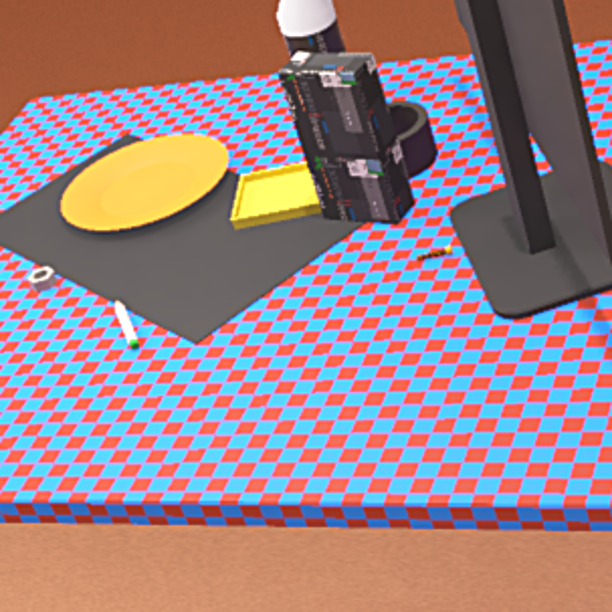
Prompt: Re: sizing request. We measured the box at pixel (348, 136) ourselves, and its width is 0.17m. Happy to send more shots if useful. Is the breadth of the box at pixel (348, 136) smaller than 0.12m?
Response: No

